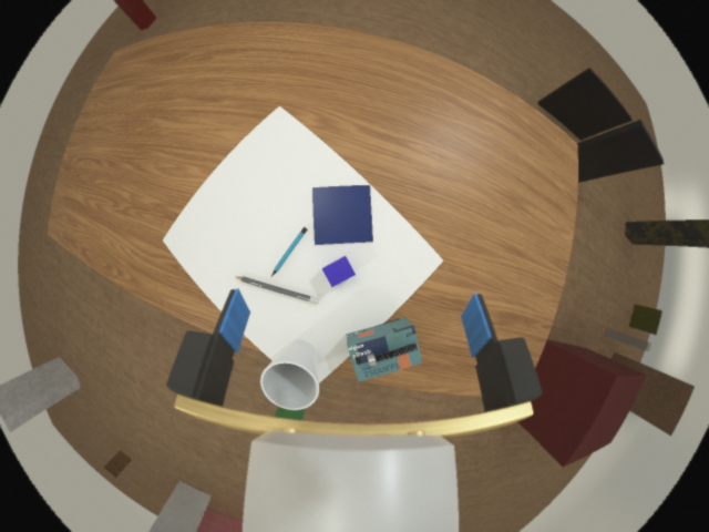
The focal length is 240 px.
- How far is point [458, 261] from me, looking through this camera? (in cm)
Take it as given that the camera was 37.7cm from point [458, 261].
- 37.7cm
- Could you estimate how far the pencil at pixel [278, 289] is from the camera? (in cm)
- about 35.5cm
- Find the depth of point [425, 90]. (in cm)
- about 35.1cm
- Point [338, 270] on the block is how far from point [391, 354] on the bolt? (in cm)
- about 13.7cm
